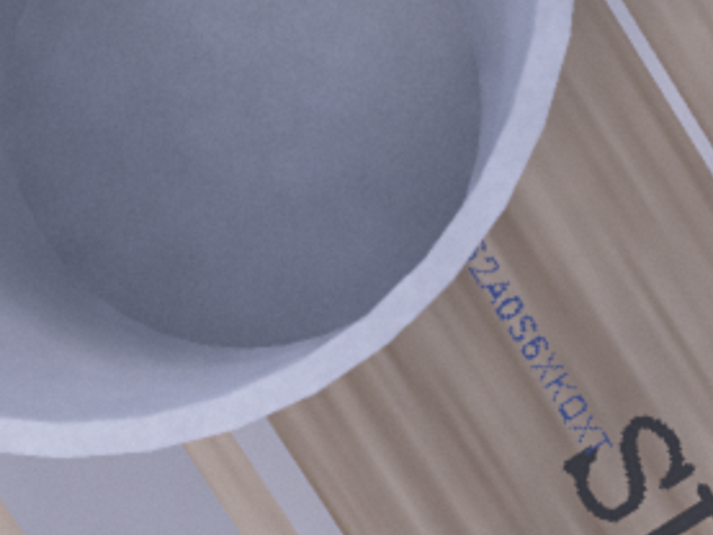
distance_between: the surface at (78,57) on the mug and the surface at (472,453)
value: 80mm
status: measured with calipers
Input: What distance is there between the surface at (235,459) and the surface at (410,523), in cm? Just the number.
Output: 2.8
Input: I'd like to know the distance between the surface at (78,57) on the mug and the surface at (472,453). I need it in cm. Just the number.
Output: 8
